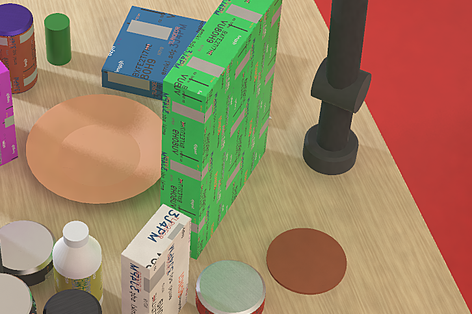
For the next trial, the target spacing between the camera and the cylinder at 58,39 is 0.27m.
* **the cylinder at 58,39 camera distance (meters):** 1.8
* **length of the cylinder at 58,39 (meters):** 0.08
